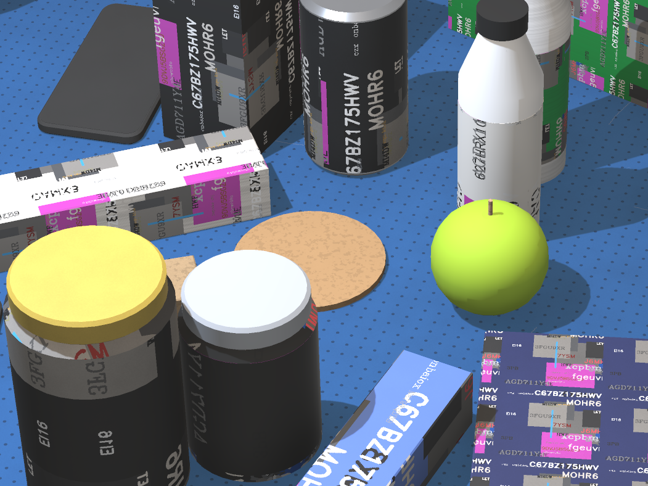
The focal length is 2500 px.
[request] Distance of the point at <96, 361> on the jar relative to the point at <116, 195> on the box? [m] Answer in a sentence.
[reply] In the real scene, the point at <116, 195> on the box and the point at <96, 361> on the jar are separated by 0.3 metres, point to point.
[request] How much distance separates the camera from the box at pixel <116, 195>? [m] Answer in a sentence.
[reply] The range from the camera to the box at pixel <116, 195> is 1.5 metres.
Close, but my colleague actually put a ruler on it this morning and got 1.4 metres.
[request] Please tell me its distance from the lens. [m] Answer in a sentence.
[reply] The box at pixel <116, 195> has a depth from the camera of 1.4 metres.
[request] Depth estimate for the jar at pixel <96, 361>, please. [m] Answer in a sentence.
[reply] The range from the camera to the jar at pixel <96, 361> is 1.2 metres.
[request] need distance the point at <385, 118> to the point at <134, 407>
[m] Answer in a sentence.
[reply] The point at <385, 118> and the point at <134, 407> are 0.3 metres apart.
